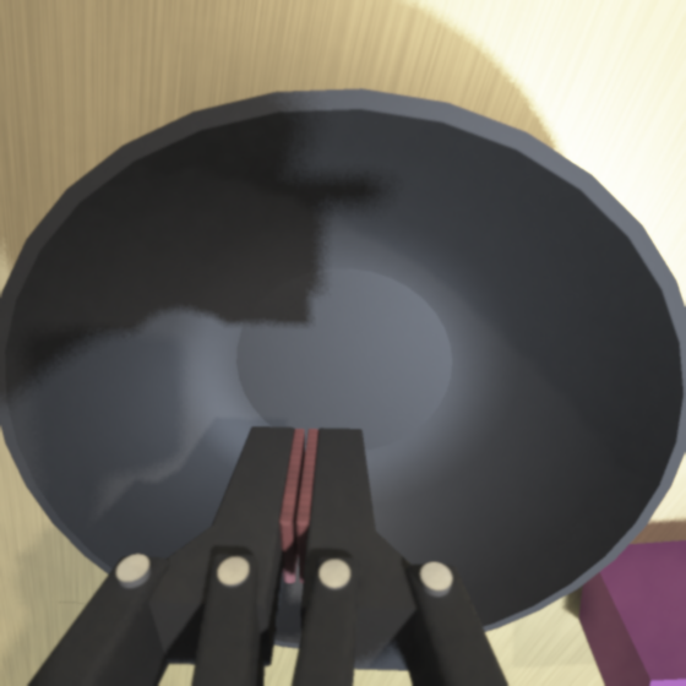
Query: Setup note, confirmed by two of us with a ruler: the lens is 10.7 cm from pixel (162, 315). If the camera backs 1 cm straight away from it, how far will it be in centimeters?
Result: 11.7
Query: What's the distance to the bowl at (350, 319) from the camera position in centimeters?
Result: 11.5
